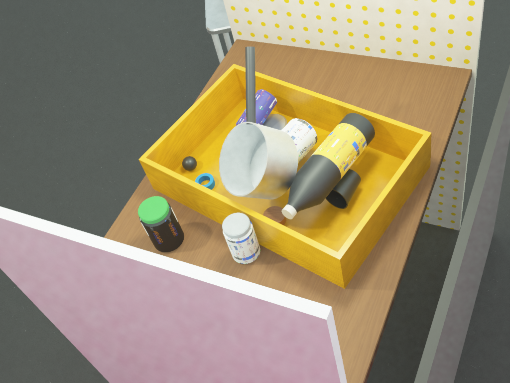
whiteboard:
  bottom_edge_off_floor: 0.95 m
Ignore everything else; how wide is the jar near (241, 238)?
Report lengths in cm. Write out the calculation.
Depth ≈ 139.7 cm
Opposite edges: (227, 243), (255, 233)
Span in pixels = √((255 - 227)² + (243 - 233)²) = 30 px
Focal length ≈ 620 px
True span = depth × span in pixels / focal length = 139.7 × 30 / 620 = 6.8 cm
